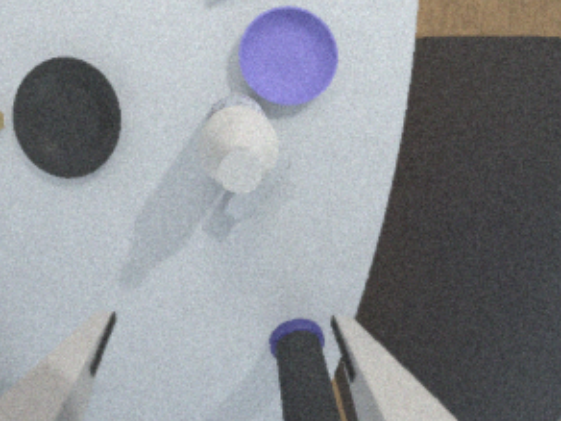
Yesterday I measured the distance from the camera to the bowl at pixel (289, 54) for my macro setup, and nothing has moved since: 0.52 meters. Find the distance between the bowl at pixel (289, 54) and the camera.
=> 0.52 meters.
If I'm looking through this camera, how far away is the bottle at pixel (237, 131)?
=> 0.343 meters.
